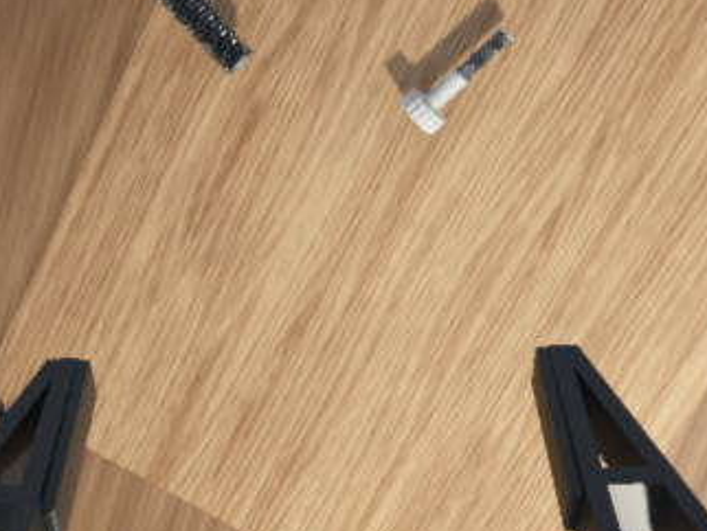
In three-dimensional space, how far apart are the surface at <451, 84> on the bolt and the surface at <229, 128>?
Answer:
approximately 99 millimeters
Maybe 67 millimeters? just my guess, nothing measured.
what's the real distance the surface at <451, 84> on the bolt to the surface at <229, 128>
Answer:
approximately 99 millimeters
